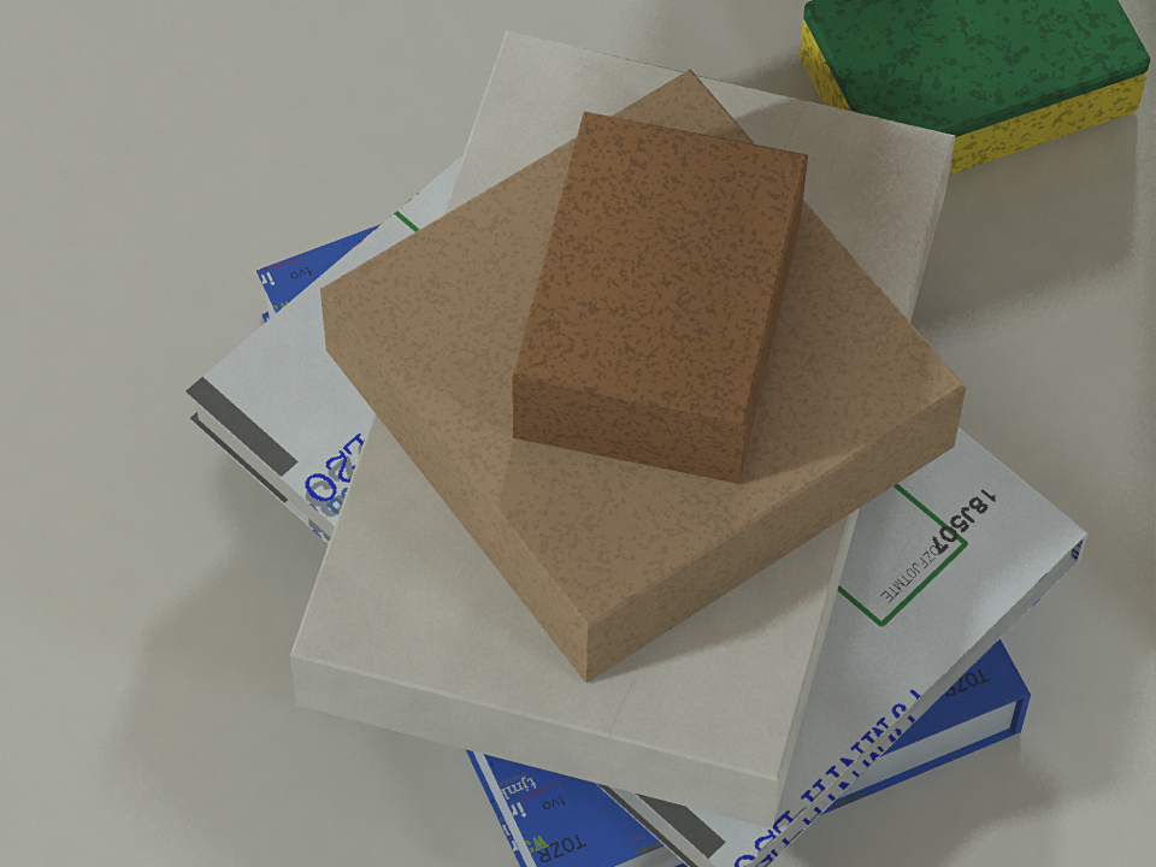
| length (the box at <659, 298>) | 83 mm |
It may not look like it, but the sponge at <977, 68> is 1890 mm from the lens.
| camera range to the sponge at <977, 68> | 1890 mm |
